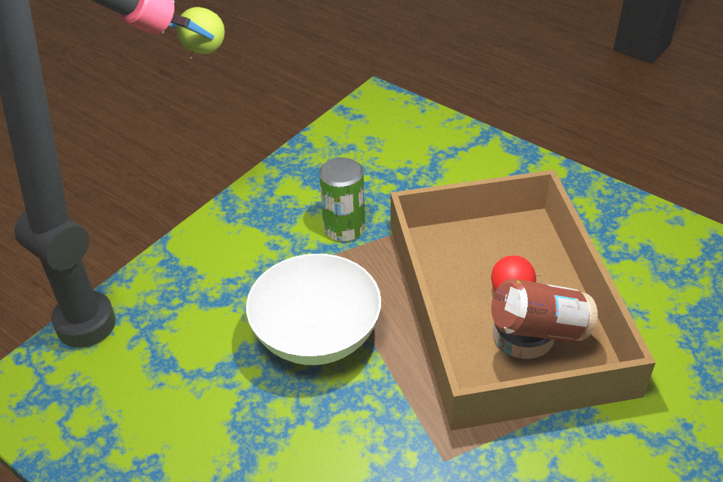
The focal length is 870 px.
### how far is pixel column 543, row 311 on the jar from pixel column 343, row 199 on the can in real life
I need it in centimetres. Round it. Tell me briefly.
approx 36 centimetres

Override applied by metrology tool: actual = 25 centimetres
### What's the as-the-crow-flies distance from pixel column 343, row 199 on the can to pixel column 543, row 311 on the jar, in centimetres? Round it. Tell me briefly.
I'll go with the given 25 centimetres.

